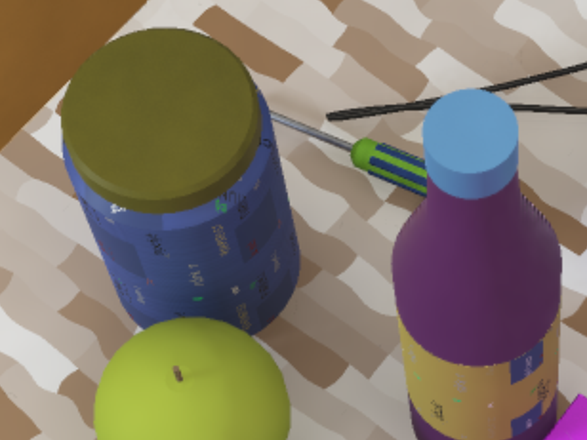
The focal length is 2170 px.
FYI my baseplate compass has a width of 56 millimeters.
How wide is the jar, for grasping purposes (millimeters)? 75 millimeters, roughly.
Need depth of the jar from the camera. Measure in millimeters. Somewhere near 779 millimeters.
